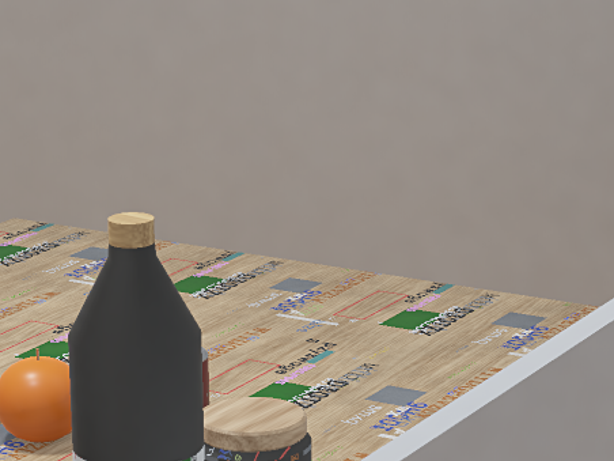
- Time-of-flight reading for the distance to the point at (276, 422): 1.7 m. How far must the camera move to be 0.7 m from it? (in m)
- 1 m
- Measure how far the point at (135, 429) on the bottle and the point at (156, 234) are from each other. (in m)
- 3.67 m
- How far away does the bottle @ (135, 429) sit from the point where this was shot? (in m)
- 1.55 m
